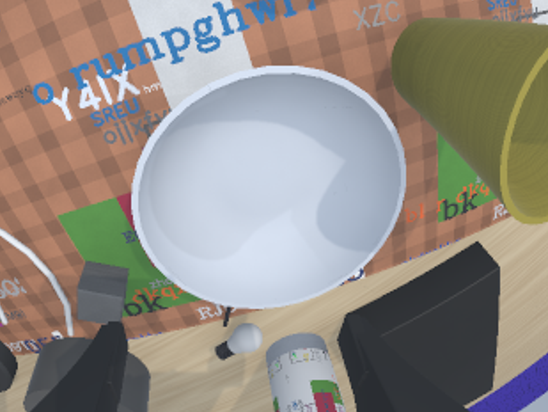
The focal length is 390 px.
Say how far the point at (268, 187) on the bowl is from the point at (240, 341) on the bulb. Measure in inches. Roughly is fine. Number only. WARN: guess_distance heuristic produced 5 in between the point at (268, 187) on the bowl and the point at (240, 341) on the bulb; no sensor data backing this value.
4
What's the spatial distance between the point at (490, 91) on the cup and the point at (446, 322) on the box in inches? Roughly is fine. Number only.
8
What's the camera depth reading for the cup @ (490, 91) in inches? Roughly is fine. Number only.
4
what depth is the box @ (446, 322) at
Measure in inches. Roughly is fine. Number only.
10
